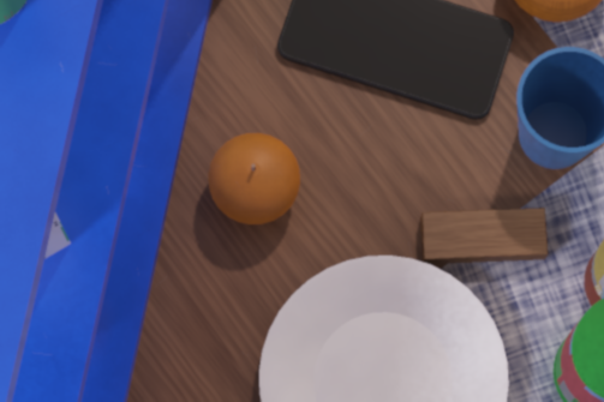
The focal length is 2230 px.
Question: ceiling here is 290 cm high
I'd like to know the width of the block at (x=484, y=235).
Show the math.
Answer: Distance ≈ 148.4 cm
Opposite edges: (483, 210), (485, 261)
Span in the image = √((485 - 483)² + (261 - 210)²) = 51 px
Physical span = distance × span in the image / focal length = 148.4 × 51 / 2230 = 3.4 cm
